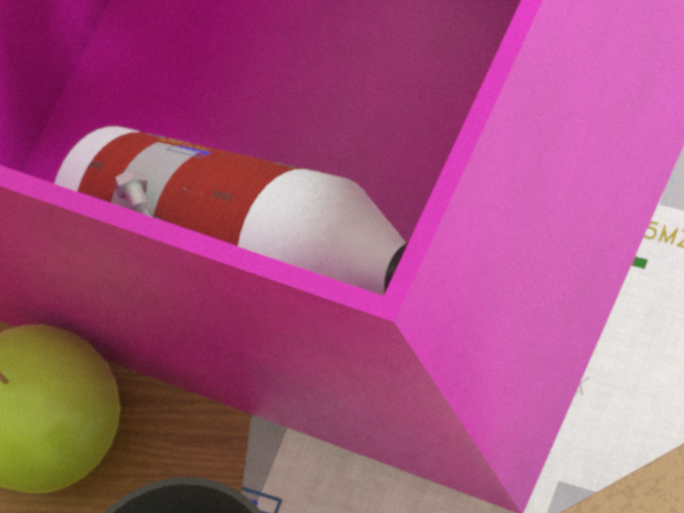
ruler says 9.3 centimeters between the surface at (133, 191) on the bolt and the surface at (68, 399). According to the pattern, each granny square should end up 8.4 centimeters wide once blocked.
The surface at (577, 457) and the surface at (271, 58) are 24.5 centimeters apart.
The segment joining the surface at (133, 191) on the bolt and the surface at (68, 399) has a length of 9.3 centimeters.
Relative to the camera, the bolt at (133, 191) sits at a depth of 104.2 centimeters.
